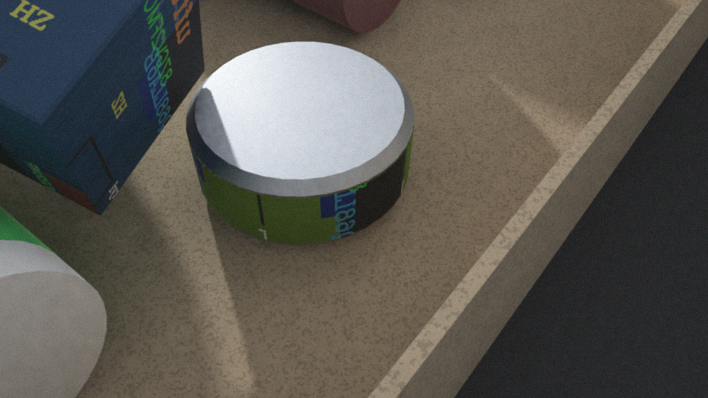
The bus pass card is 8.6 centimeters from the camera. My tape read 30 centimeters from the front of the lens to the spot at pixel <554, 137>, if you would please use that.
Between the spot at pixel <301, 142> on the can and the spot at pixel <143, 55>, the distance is 6.7 centimeters.
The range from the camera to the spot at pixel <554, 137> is 30 centimeters.
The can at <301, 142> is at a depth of 23.9 centimeters.
